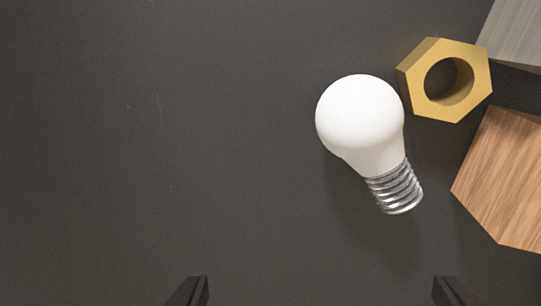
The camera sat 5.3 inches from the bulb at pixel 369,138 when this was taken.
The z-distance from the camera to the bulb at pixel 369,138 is 5.3 inches.
